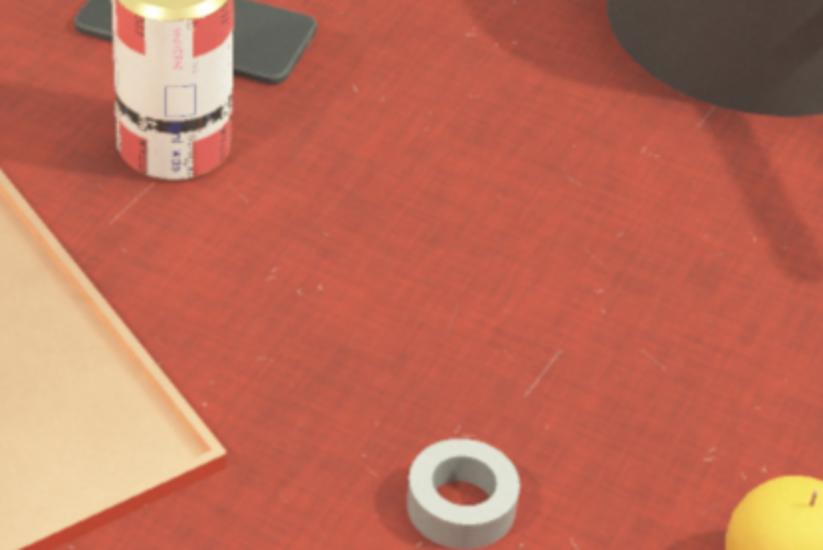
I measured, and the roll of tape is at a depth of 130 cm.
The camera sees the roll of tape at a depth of 130 cm.
